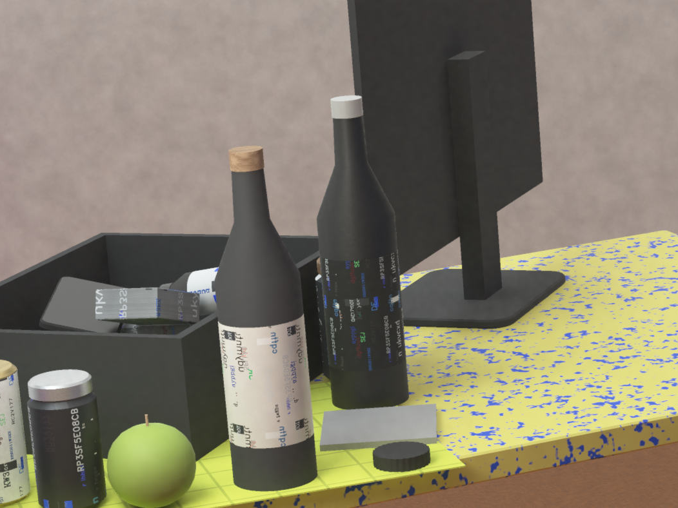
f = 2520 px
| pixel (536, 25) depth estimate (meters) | 5.4 |
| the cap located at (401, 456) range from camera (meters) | 2.3 |
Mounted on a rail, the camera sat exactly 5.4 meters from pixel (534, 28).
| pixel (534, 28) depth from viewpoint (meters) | 5.4 |
